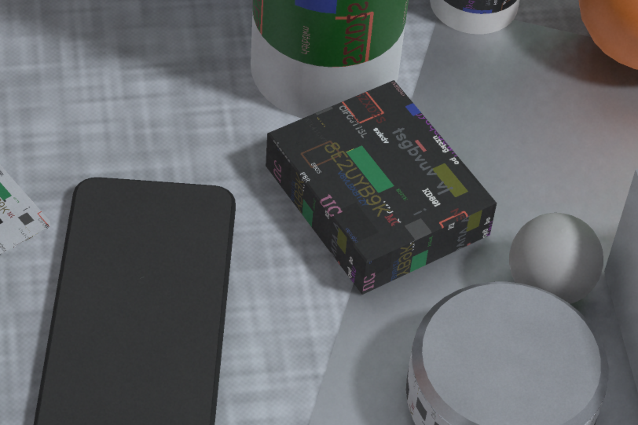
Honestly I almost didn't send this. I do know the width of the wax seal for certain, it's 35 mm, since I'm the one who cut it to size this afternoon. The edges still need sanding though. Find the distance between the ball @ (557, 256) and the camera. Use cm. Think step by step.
True size: about 4.1 cm
Endpoints: (514, 237), (601, 271)
Apparent size = sqrt((601 - 514)^2 + (271 - 237)^2) = 93 px
Focal length: about 1760 px
Distance = focal length * true size / apparent size = 1760 * 4.1 / 93 = 77.6 cm
